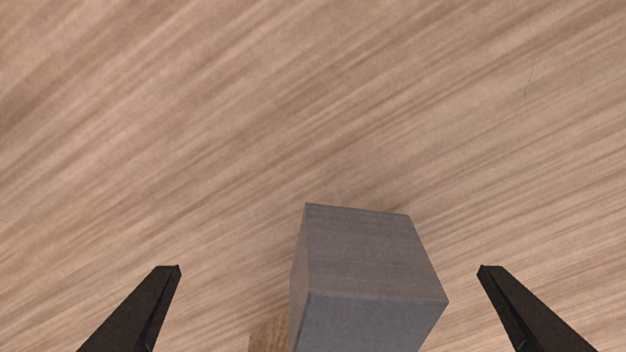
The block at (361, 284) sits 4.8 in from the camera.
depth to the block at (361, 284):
4.8 in.
